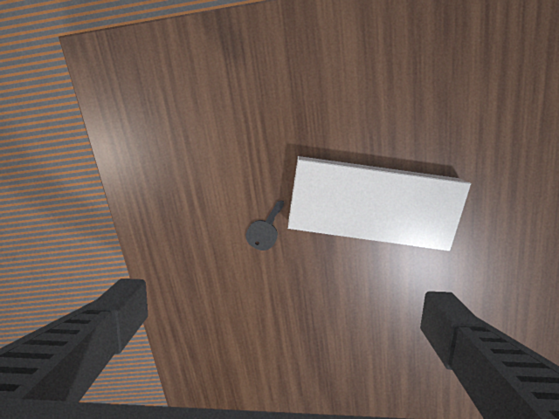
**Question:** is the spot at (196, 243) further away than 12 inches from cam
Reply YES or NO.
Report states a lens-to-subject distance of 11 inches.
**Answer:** NO

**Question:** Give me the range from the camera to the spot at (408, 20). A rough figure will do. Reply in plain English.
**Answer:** The camera depth at the spot at (408, 20) is 9 inches.

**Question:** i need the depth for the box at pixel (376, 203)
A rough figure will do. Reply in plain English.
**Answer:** The camera is separated from the box at pixel (376, 203) by 10 inches.

